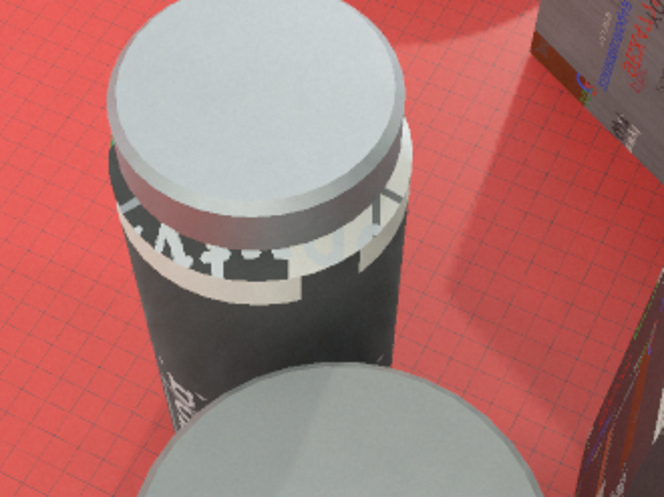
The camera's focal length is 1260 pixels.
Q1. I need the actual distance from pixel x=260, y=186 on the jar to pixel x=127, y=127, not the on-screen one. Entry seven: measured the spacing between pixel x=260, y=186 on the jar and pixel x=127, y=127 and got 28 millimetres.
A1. 28 millimetres

